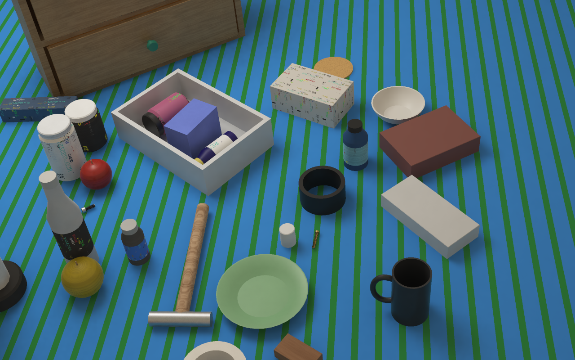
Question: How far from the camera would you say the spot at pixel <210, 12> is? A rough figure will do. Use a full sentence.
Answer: Along the camera's viewing axis, the spot at pixel <210, 12> is 1.9 m out.

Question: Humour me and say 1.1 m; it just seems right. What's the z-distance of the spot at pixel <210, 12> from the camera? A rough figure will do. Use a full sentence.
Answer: The spot at pixel <210, 12> has a depth from the camera of 1.9 m.

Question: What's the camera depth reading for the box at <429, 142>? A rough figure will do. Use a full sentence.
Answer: The range from the camera to the box at <429, 142> is 1.6 m.

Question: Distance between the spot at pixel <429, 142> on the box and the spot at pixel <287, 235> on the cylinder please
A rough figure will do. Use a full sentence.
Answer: The vector from the spot at pixel <429, 142> on the box to the spot at pixel <287, 235> on the cylinder has a length of 0.4 m.

